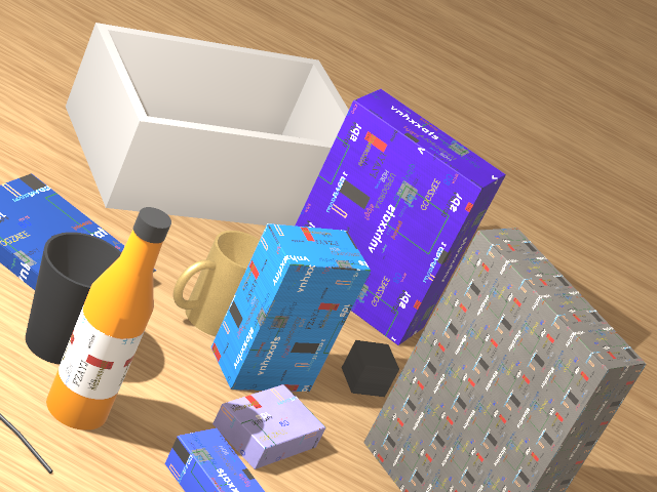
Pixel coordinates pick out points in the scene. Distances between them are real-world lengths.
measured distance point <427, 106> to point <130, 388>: 90 centimeters
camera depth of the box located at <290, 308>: 167 centimeters
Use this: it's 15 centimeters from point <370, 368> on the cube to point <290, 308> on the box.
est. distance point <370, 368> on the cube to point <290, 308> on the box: 15 centimeters
